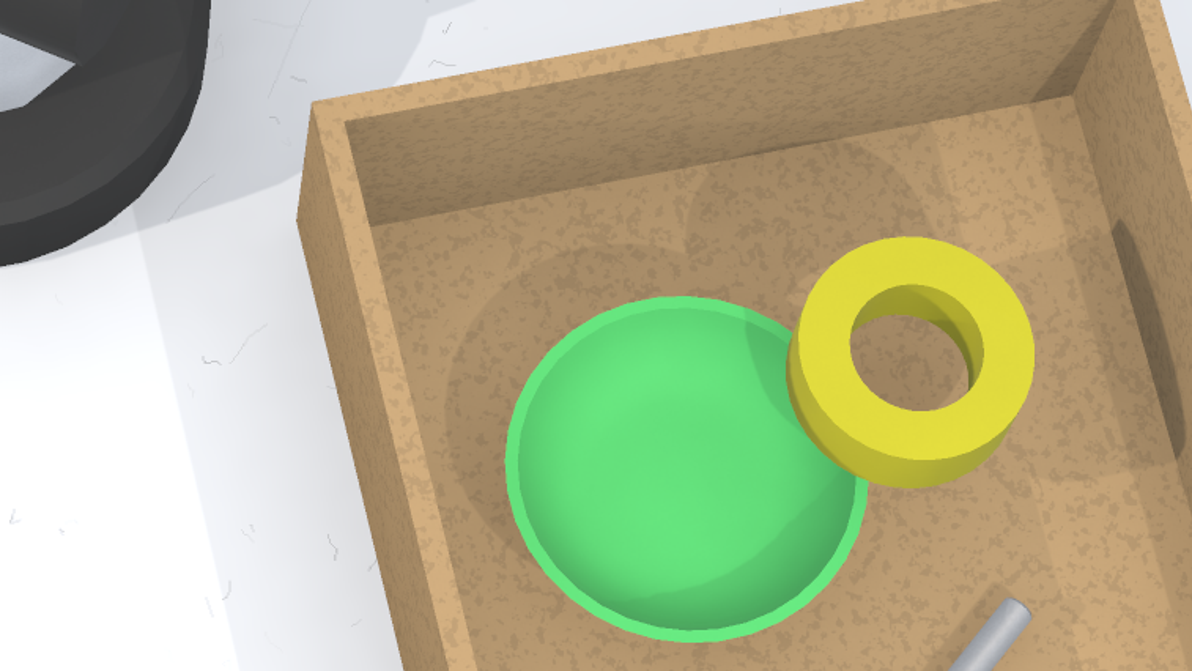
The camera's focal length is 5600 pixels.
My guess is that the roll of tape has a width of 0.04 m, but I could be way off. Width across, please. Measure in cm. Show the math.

Distance ≈ 130.9 cm
Opposite edges: (804, 309), (1015, 415)
Size in the image = √((1015 - 804)² + (415 - 309)²) = 236 px
Actual size = distance × size in the image / focal length = 130.9 × 236 / 5600 = 5.5 cm
